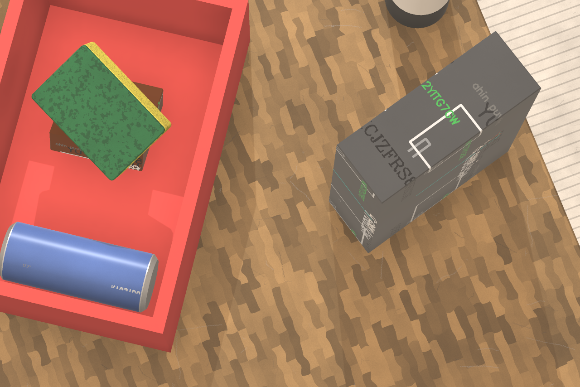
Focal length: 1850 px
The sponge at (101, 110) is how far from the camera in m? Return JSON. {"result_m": 1.59}
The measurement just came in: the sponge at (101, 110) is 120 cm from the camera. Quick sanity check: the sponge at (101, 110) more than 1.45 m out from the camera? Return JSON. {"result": false}
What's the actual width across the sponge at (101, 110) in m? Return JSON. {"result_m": 0.05}
